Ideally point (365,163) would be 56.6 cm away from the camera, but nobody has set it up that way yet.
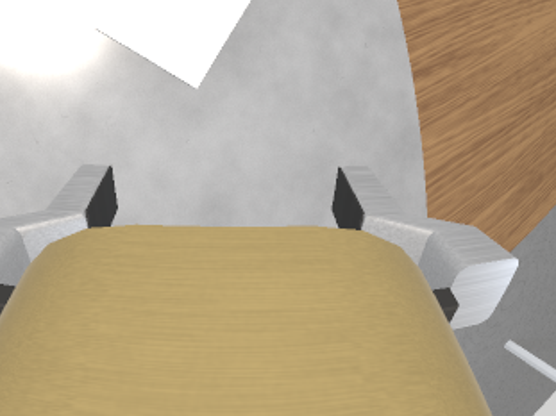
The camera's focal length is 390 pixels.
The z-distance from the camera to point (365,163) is 26.5 cm.
